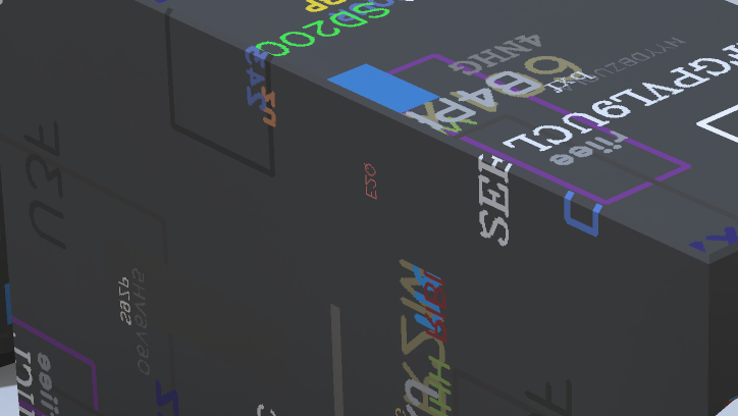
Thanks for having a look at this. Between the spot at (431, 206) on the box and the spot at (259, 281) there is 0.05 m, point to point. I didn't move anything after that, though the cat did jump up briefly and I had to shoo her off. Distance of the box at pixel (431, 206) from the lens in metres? That's 0.6 meters.
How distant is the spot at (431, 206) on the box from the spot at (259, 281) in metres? The stated value is 0.05 meters.
